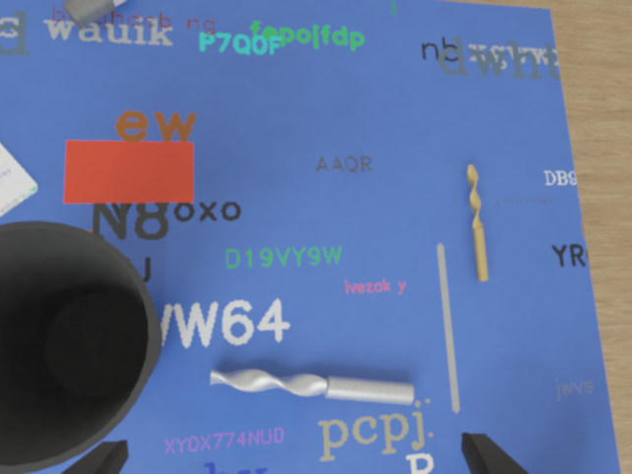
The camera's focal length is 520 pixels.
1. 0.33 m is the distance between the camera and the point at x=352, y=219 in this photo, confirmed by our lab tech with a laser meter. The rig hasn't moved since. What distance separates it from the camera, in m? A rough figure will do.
0.33 m
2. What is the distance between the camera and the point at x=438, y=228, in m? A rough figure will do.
0.34 m
